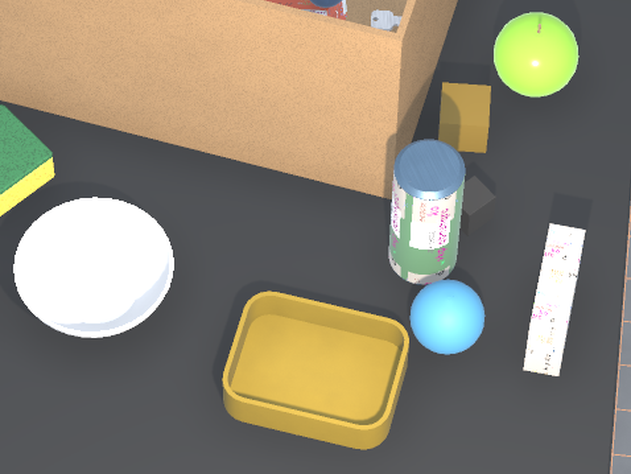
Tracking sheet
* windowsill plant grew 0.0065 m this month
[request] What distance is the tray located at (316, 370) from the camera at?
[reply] Somewhere near 2.23 m.
